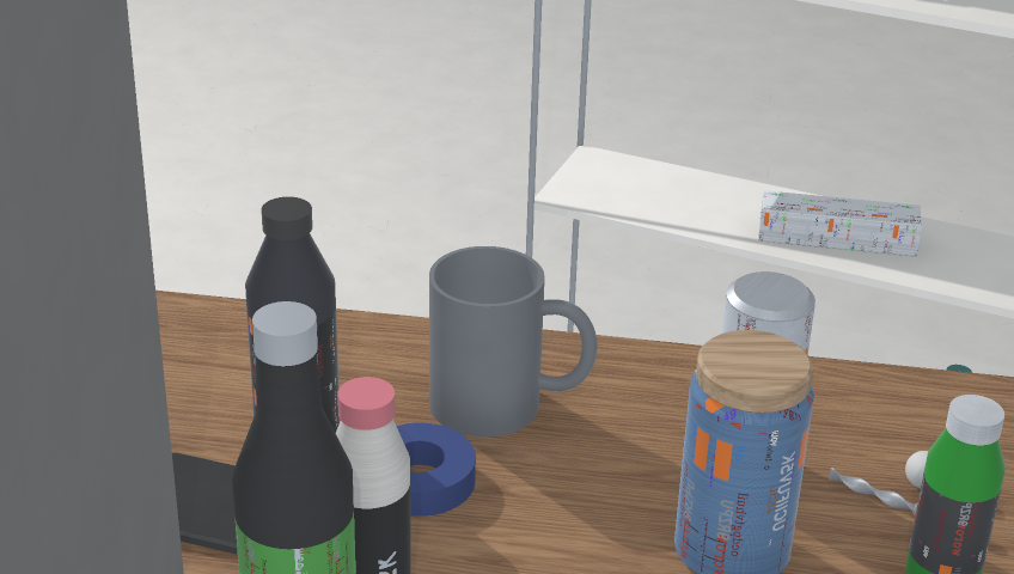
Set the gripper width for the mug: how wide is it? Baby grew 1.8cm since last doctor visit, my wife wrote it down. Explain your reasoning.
Distance from the camera ≈ 109.1 cm
Opposite edges: (429, 341), (596, 341)
Span in pixels = 596 - 429 = 167 px
Focal length ≈ 1700 px
Actual span = distance from the camera * span in pixels / focal length = 109.1 * 167 / 1700 = 10.7 cm
